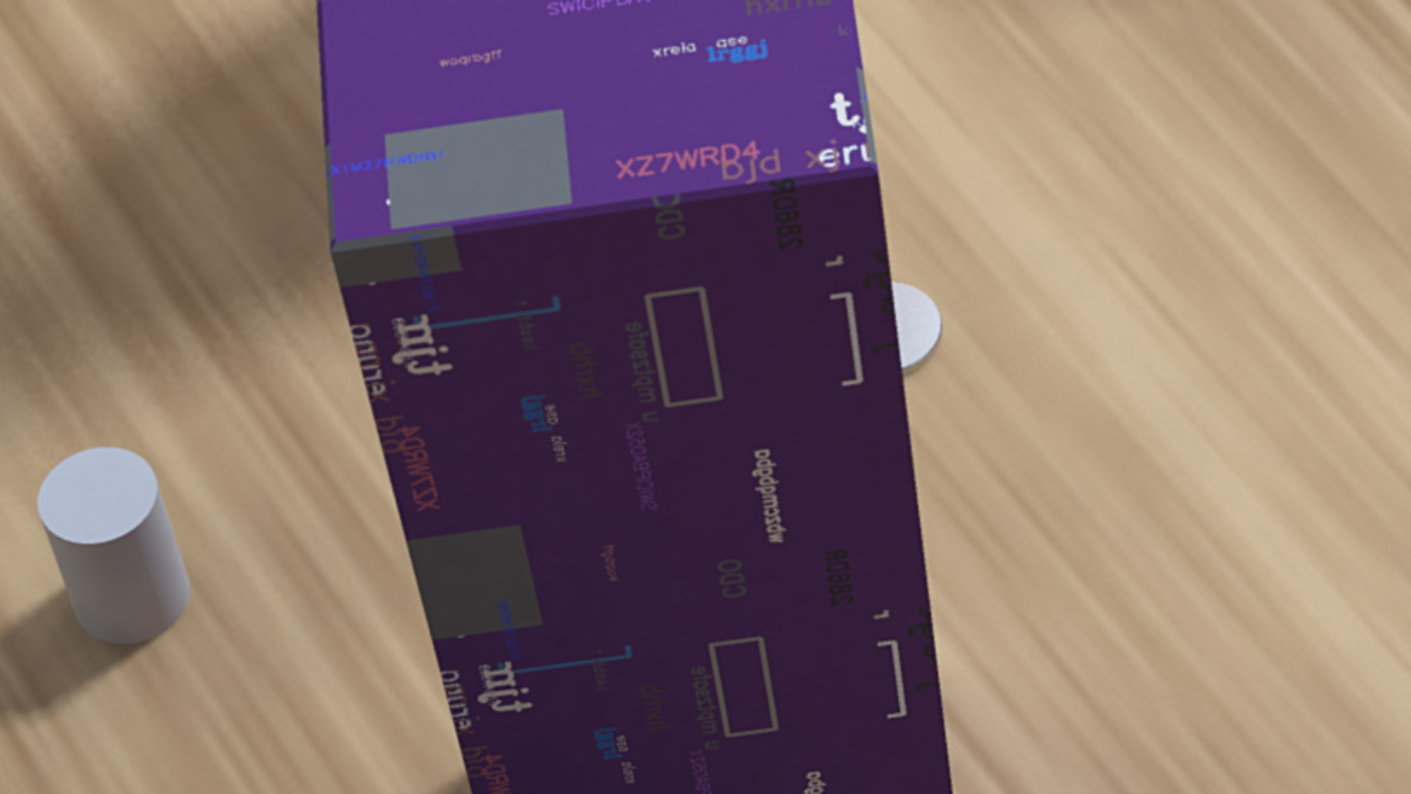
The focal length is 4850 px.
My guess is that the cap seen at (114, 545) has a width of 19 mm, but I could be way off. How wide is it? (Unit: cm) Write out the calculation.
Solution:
Distance from the camera ≈ 76.7 cm
Endpoints: (58, 564), (171, 526)
Size in the image = √((171 − 58)² + (564 − 526)²) = 119 px
Actual size = distance from the camera × size in the image ÷ focal length = 76.7 × 119 ÷ 4850 = 1.9 cm
